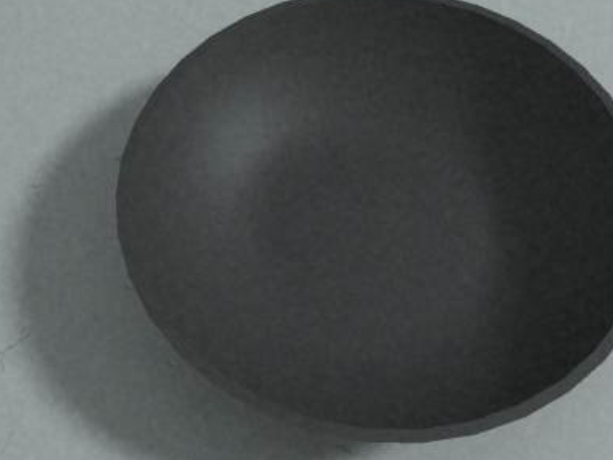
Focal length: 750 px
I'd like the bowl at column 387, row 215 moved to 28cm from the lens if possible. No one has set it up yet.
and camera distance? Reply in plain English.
The distance between the lens and the bowl at column 387, row 215 is 21.9cm.
